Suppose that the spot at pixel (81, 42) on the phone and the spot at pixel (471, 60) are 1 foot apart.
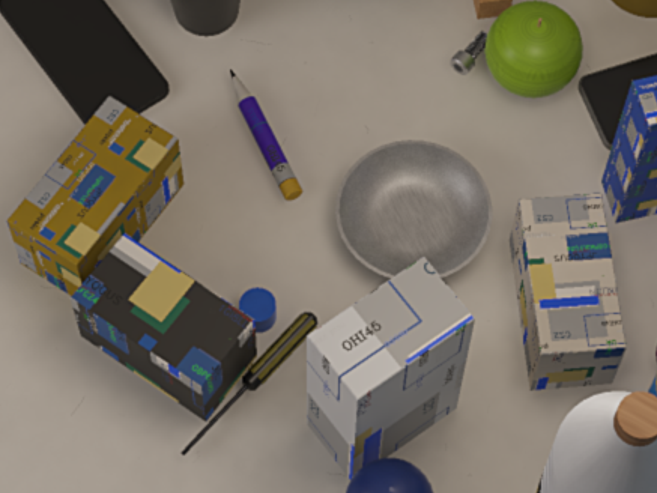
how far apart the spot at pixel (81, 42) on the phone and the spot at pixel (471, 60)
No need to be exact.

1 foot

